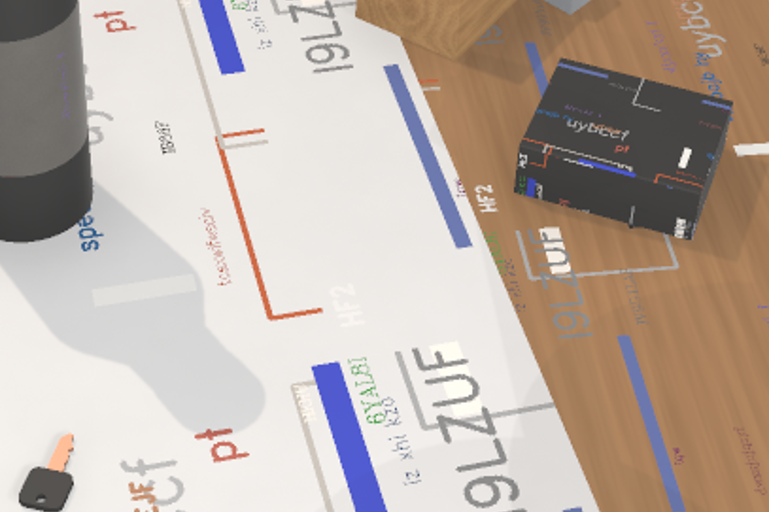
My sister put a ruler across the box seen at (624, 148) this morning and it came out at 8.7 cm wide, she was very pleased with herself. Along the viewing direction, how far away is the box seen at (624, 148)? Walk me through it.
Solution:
Actual span = 8.7 cm (from the question)
Edge pixels: (532, 122), (714, 171)
Span in pixels = √((714 - 532)² + (171 - 122)²) = 188 px
Focal length ≈ 1970 px
Depth = focal length × actual span / span in pixels = 1970 × 8.7 / 188 = 91.2 cm
